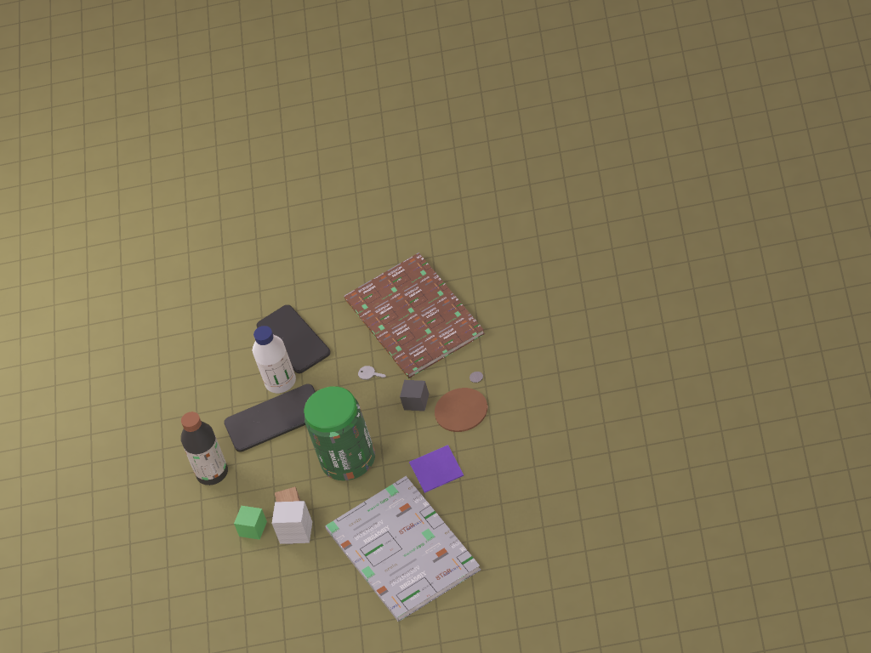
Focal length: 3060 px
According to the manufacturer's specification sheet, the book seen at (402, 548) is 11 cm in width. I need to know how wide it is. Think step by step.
Actual span ≈ 11.0 cm, as given
So the width is 11.0 cm.
